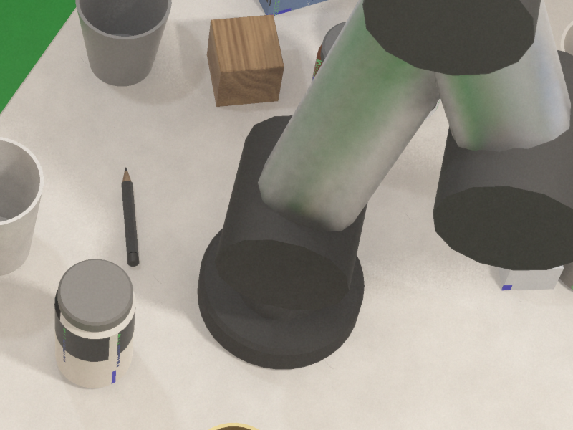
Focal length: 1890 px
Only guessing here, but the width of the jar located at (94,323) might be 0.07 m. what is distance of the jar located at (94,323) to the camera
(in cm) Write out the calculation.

True span ≈ 6.2 cm
Opposite edges: (54, 323), (134, 323)
Apparent span = 134 - 54 = 80 px
Depth = focal length × true span / apparent span = 1890 × 6.2 / 80 = 146.5 cm
